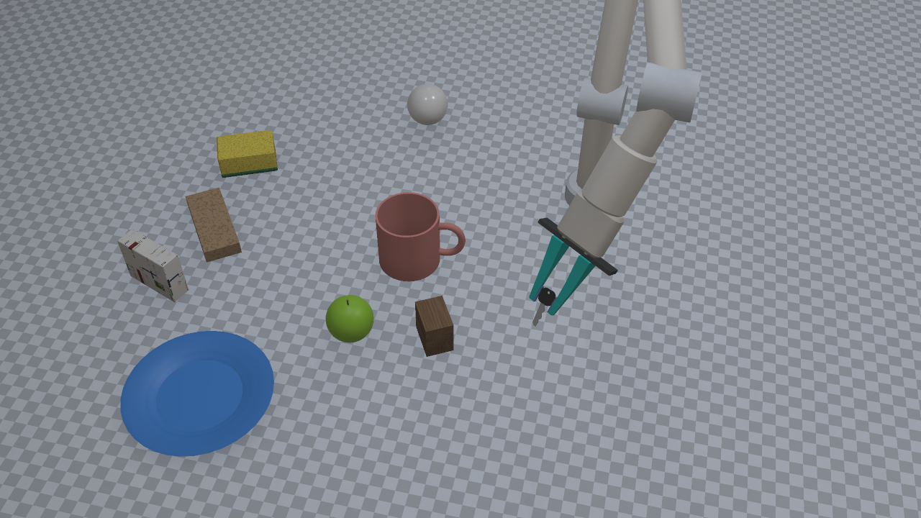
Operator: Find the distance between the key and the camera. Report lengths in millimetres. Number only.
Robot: 1132
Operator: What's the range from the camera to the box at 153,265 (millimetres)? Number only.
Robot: 1243
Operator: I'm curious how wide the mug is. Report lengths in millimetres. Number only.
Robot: 118
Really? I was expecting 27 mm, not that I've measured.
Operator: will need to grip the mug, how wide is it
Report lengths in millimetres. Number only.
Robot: 118
